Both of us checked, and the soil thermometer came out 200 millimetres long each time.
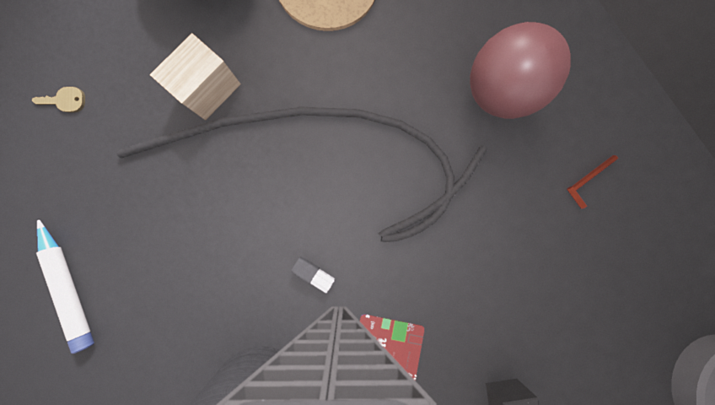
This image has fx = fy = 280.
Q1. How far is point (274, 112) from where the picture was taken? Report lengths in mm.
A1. 233 millimetres

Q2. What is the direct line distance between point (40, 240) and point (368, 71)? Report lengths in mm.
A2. 292 millimetres

